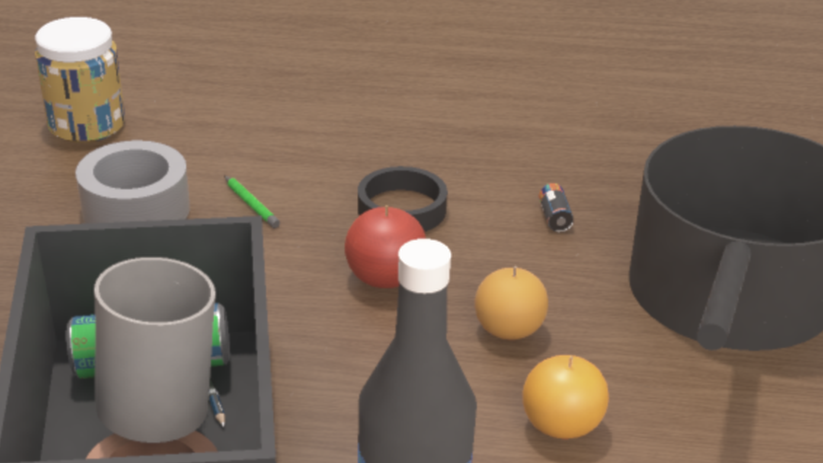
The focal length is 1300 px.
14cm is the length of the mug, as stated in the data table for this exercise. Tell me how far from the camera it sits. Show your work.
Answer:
Actual span: about 14.0 cm (from the question)
Endpoints: (154, 258), (154, 441)
Span in the image = 441 - 258 = 183 px
Distance = focal length * actual span / span in the image = 1300 * 14.0 / 183 = 99.5 cm
